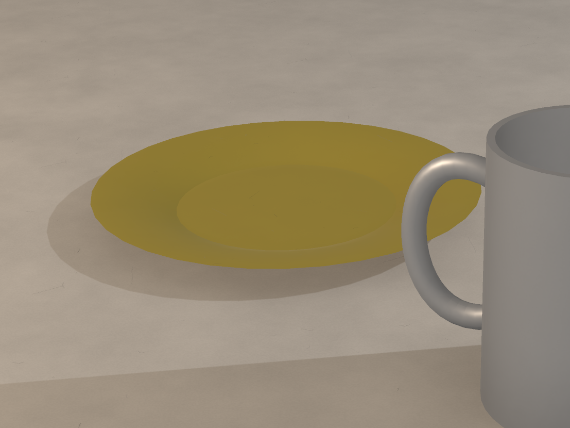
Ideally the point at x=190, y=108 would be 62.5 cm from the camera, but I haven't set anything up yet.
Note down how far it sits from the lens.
About 85.6 cm.
